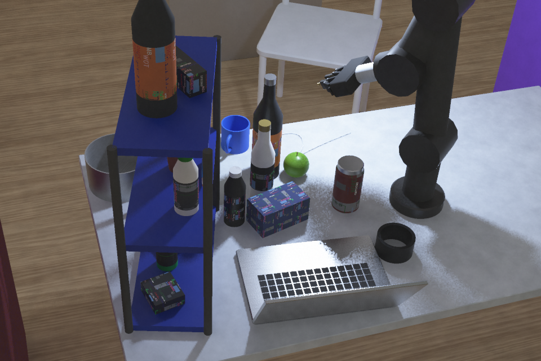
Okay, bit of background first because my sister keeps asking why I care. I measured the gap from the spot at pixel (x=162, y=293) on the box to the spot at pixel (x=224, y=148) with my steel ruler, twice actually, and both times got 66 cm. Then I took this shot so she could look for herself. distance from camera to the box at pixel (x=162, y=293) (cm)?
The box at pixel (x=162, y=293) sits 203 cm from the camera.

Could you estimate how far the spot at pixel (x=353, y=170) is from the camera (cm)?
The camera is separated from the spot at pixel (x=353, y=170) by 227 cm.

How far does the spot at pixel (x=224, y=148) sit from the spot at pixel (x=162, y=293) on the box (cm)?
In the real scene, the spot at pixel (x=162, y=293) on the box and the spot at pixel (x=224, y=148) are separated by 66 cm, point to point.

